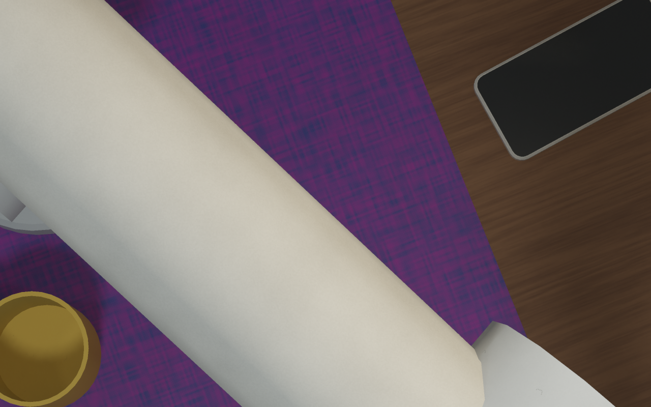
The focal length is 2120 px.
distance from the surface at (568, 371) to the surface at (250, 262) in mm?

~128 mm.

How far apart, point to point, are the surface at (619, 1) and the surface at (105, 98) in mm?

~768 mm.

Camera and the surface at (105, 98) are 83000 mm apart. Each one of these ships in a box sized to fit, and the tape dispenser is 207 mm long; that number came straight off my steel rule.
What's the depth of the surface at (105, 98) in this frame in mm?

About 790 mm, going by the photo. Is 83000 mm a typo?

